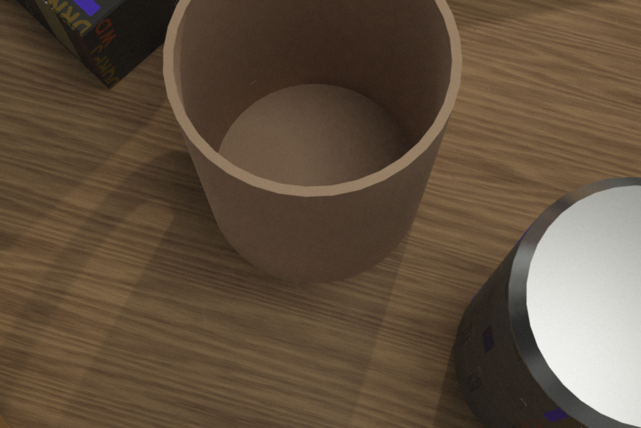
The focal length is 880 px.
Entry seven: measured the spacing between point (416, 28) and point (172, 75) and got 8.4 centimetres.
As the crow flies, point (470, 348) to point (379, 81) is 11.2 centimetres.
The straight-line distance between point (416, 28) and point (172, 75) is 8.4 centimetres.
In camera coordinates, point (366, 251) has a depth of 31.6 centimetres.
